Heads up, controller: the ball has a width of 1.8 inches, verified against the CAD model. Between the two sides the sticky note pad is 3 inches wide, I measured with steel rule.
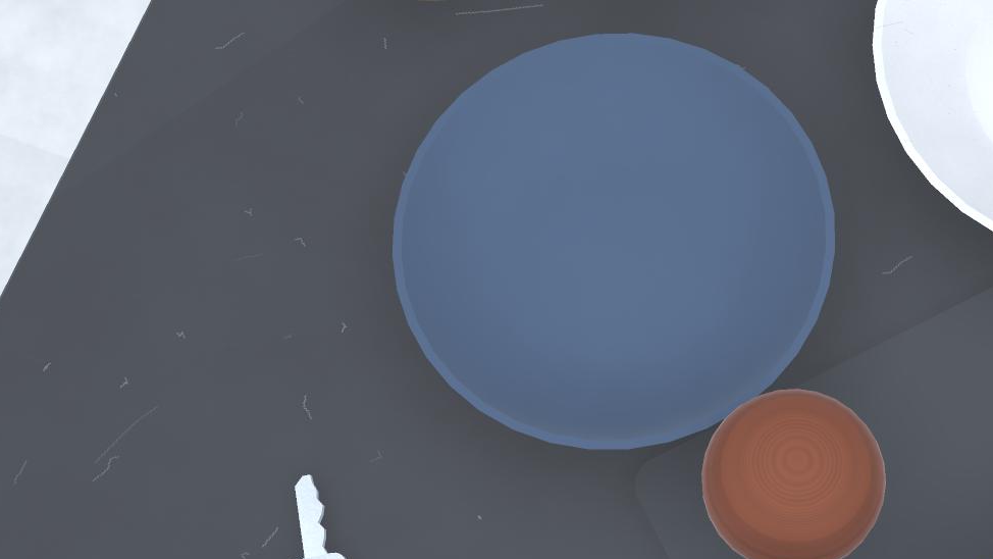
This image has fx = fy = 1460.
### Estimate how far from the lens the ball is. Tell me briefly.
The depth at the ball is 14 inches.

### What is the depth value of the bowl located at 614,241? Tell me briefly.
The depth of the bowl located at 614,241 is 16.6 inches.

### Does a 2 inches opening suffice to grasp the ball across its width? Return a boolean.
True

